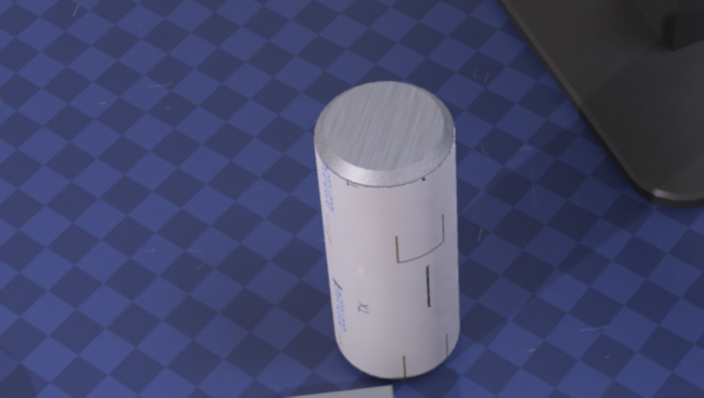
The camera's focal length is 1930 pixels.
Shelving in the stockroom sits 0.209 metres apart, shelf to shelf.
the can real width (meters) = 0.052
